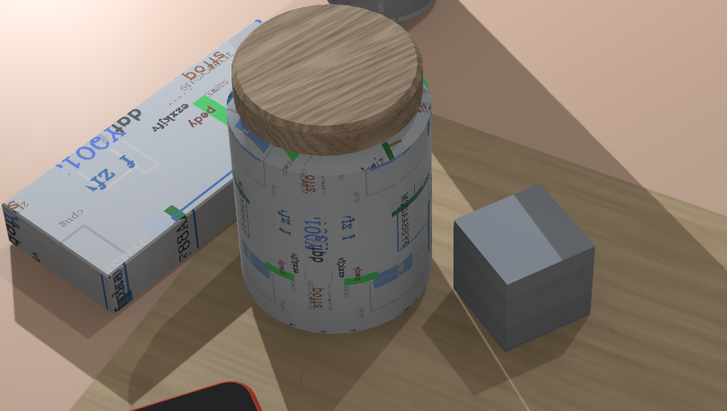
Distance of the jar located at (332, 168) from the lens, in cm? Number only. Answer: 77.9
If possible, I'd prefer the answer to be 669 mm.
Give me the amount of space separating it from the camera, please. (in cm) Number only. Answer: 77.9
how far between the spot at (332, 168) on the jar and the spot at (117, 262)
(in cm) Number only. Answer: 11.4
